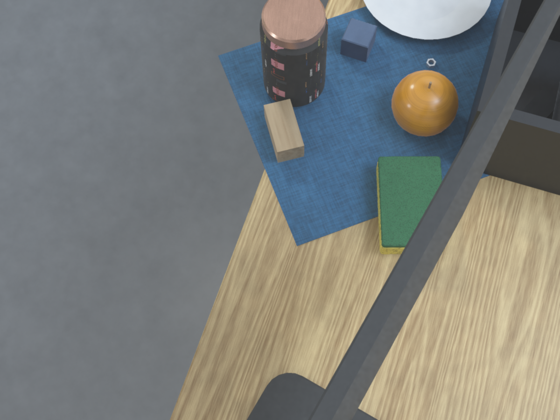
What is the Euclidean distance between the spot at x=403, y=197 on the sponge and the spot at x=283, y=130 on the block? 14.7 centimeters.
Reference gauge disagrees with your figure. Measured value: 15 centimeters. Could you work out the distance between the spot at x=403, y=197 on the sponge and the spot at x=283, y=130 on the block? 15 centimeters.
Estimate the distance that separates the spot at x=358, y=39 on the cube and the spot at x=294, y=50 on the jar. 13 centimeters.
